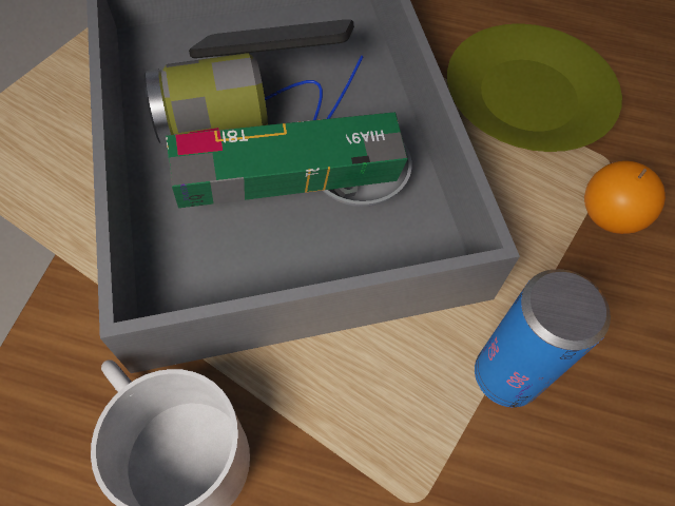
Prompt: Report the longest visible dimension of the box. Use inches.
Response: 7.5

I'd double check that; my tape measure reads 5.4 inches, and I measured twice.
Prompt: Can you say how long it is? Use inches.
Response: 5.4

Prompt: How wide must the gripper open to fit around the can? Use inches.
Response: 1.5

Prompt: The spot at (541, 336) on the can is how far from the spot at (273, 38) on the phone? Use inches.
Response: 10.3

